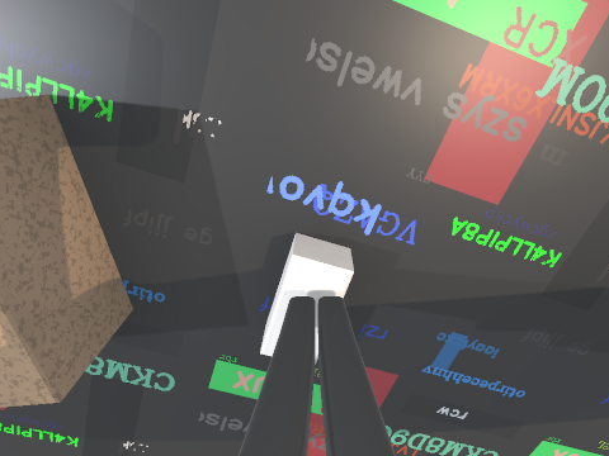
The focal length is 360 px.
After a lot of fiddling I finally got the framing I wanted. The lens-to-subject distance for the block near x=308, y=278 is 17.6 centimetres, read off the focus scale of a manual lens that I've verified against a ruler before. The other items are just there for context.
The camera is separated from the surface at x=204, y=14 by 15.7 centimetres.
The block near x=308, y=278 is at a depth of 17.6 centimetres.
